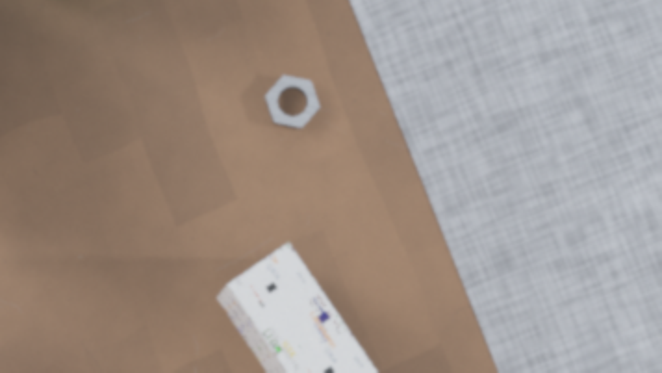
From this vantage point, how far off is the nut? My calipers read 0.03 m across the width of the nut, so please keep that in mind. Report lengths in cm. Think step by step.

Physical size ≈ 3.0 cm (given)
Endpoints: (265, 97), (318, 107)
Size in the image = √((318 - 265)² + (107 - 97)²) = 54 px
Focal length ≈ 3950 px
Depth = focal length × physical size / size in the image = 3950 × 3.0 / 54 = 219.4 cm
